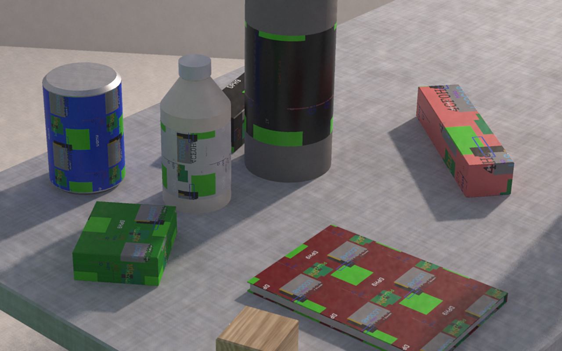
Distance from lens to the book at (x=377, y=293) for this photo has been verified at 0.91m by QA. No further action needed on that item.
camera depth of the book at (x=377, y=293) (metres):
0.91
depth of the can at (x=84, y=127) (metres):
1.012
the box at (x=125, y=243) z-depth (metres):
0.933
